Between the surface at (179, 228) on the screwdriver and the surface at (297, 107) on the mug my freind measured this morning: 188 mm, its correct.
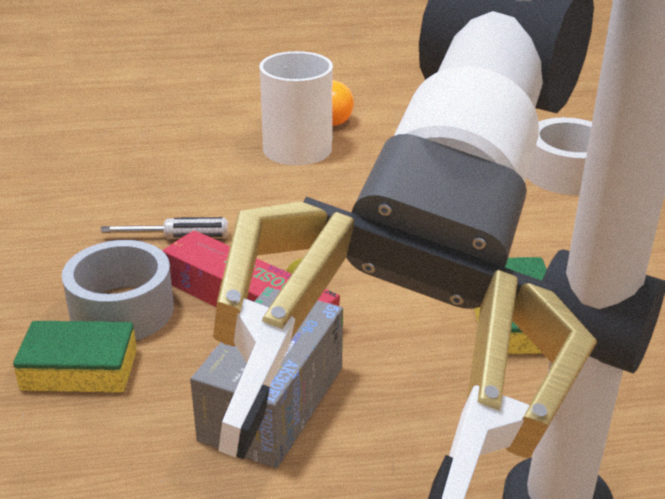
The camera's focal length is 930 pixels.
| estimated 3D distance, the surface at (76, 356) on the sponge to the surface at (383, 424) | 231 mm. |
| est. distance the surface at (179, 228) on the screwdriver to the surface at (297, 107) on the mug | 188 mm. |
